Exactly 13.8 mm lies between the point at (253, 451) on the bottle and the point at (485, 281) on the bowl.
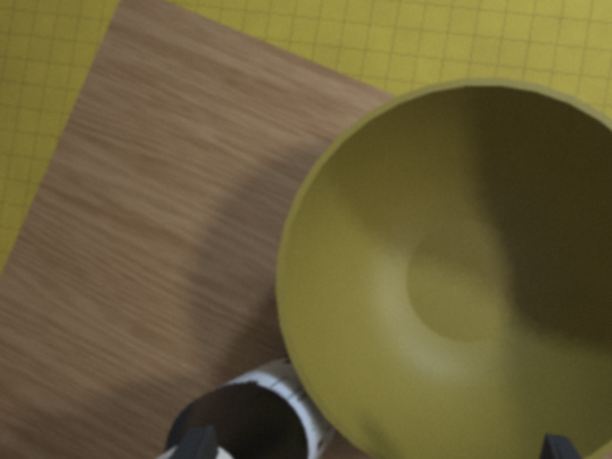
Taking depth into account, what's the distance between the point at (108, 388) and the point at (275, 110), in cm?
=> About 18 cm
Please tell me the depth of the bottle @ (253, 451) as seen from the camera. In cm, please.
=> About 15.9 cm
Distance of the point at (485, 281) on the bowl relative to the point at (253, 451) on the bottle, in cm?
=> 13.8 mm can't be right. It looks like about 13.8 cm.
